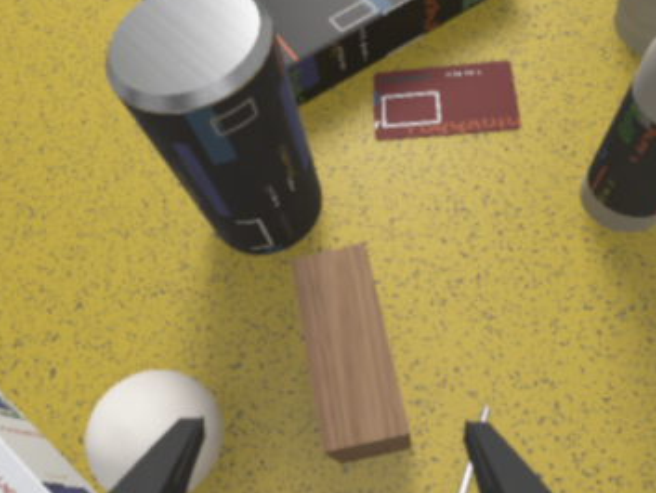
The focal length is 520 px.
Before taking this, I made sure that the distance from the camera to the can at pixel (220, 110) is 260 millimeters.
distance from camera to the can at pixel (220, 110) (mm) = 260
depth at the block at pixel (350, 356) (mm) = 275
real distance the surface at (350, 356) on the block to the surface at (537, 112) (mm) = 266
